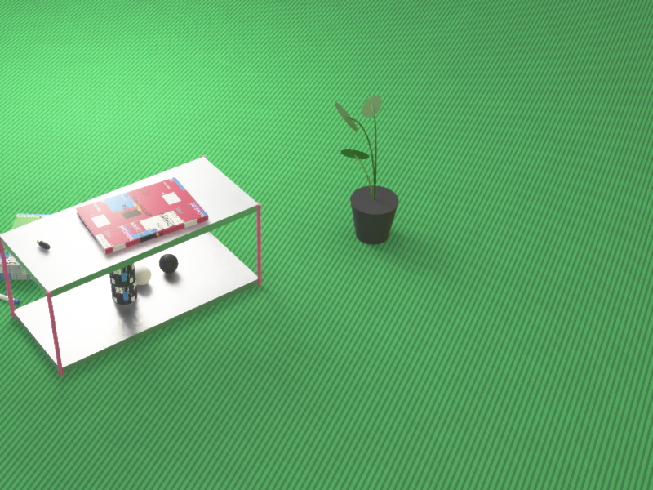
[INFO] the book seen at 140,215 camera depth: 8 feet
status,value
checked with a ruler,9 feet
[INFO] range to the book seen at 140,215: 9 feet
